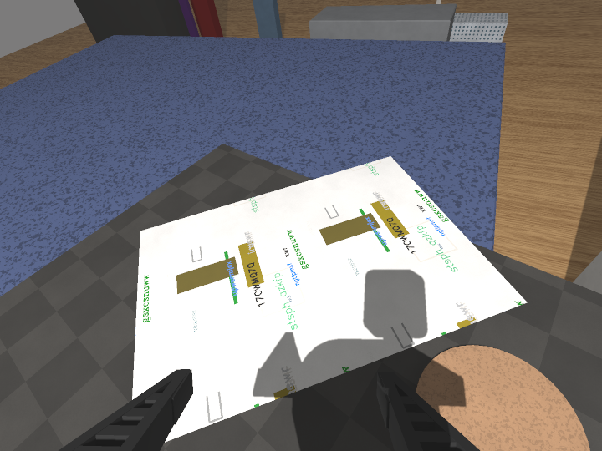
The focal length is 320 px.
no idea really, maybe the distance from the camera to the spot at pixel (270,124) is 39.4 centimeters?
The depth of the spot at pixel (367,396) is 21.3 centimeters.
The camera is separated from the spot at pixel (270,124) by 46.9 centimeters.
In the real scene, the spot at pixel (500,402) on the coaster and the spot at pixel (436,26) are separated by 137.6 centimeters, point to point.
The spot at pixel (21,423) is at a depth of 22.6 centimeters.
